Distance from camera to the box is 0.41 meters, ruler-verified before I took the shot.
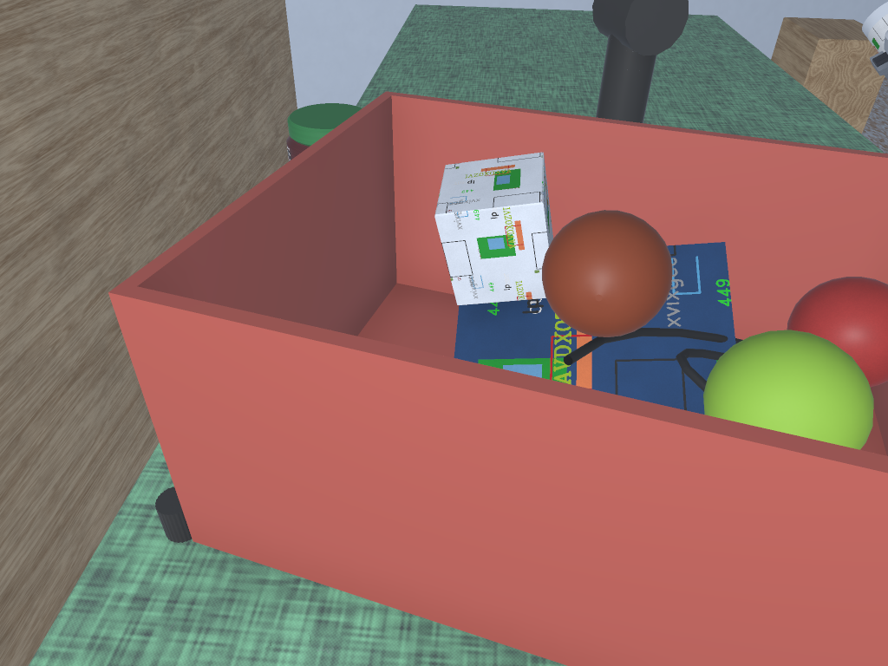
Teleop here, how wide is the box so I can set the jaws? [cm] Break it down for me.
Distance = 41.0 cm (your figure)
Endpoints: (439, 237), (550, 224)
Apparent span = √((550 - 439)² + (237 - 224)²) = 112 px
Focal length ≈ 660 px
Real span = distance × apparent span / focal length = 41.0 × 112 / 660 = 7.0 cm
